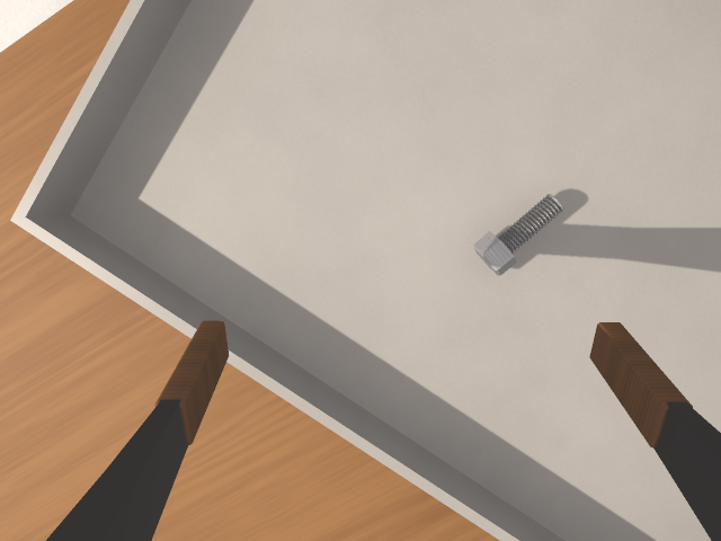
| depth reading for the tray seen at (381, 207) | 180 millimeters |
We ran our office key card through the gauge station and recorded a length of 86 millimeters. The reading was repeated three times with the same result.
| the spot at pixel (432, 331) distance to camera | 185 millimeters |
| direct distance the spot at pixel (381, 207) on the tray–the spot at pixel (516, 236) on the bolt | 47 millimeters |
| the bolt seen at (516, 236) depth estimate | 170 millimeters |
